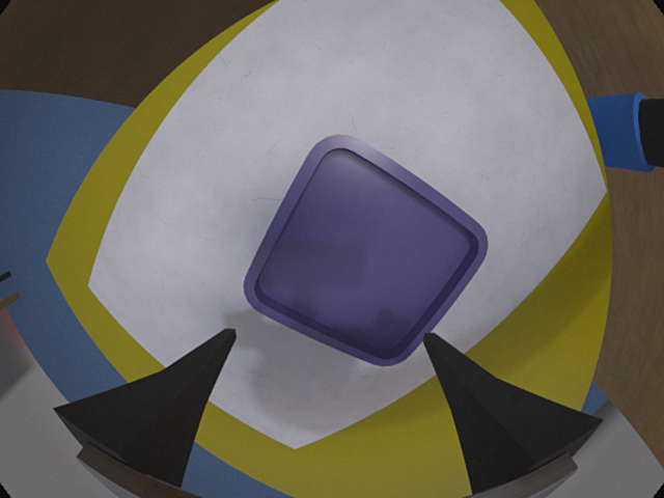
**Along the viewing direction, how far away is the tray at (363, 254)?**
5.8 in

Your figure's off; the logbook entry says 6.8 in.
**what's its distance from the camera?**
6.8 in

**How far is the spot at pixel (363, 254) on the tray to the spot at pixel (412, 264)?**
1.4 in

